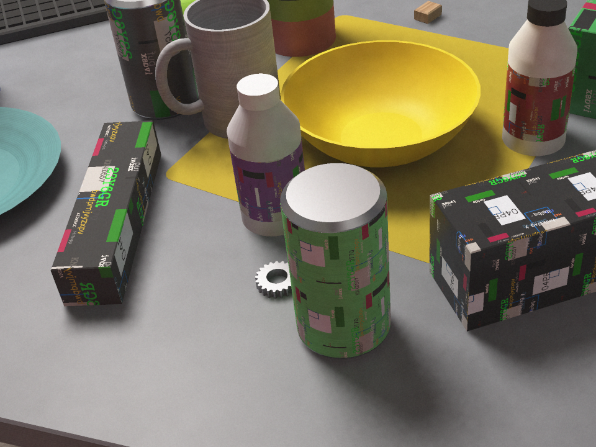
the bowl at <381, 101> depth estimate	32.1 inches.
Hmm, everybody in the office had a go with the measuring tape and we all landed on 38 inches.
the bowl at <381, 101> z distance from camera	38 inches.
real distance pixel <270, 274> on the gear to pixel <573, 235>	10.3 inches.
